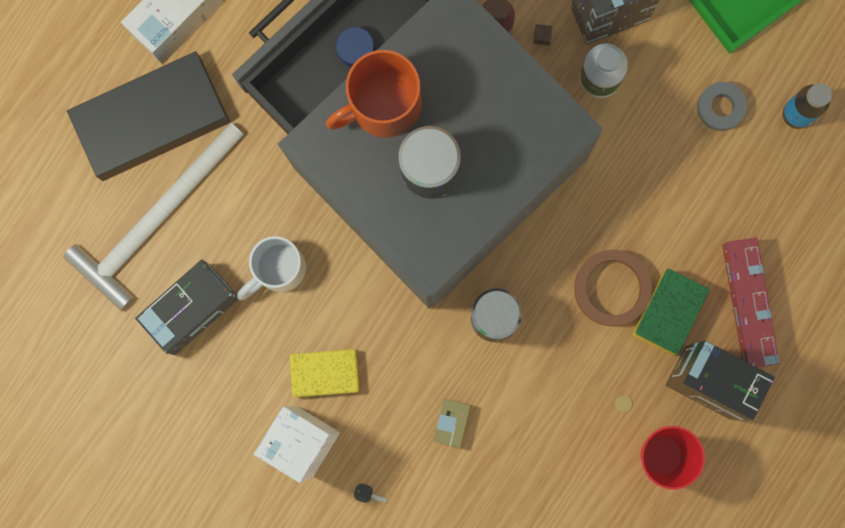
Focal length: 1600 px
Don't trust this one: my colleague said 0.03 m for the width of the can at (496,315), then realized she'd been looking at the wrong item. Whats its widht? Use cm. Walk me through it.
Distance ≈ 208.5 cm
Edge pixels: (473, 304), (518, 326)
Span in the image = √((518 − 473)² + (326 − 304)²) = 50 px
True span = distance × span in the image / focal length = 208.5 × 50 / 1600 = 6.5 cm
